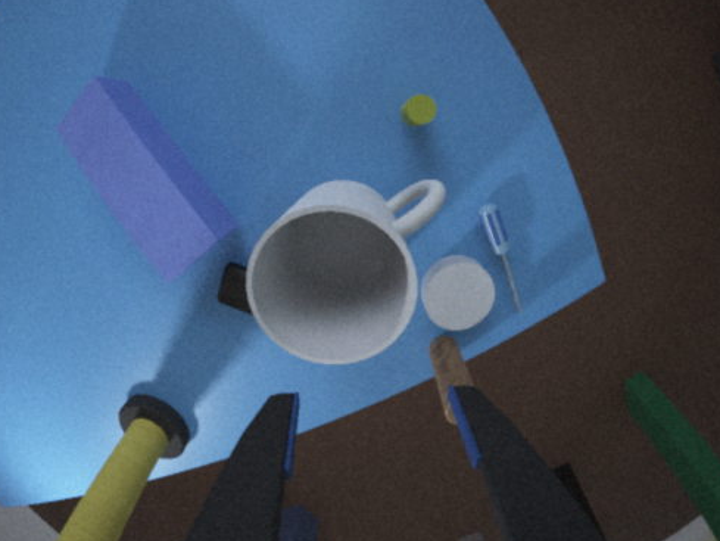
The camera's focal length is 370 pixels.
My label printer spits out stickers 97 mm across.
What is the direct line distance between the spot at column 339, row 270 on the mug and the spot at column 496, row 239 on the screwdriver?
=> The distance is about 128 mm.
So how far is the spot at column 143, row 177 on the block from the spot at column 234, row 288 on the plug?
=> 116 mm
